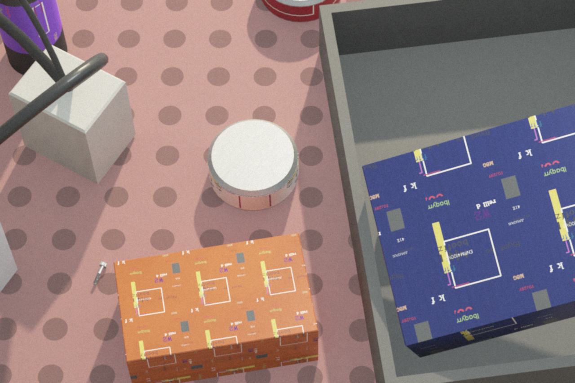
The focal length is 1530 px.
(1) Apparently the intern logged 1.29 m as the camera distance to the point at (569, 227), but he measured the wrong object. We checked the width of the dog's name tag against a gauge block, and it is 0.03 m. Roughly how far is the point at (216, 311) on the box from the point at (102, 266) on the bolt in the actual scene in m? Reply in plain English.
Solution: My estimate is 0.14 m.
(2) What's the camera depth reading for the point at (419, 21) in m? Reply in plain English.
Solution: The point at (419, 21) sits about 1.49 m away.
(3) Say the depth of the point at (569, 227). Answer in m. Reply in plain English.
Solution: 1.27 m, roughly.
